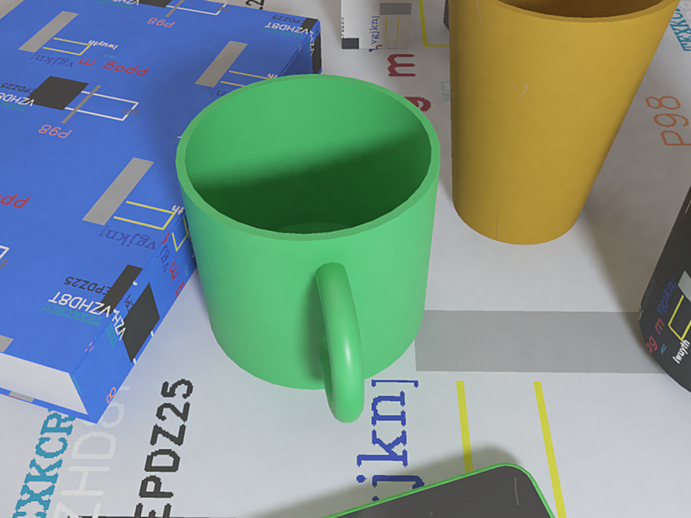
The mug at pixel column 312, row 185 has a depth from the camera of 324 mm.
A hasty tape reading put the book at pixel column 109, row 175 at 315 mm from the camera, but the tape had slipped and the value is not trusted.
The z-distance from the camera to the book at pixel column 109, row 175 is 320 mm.
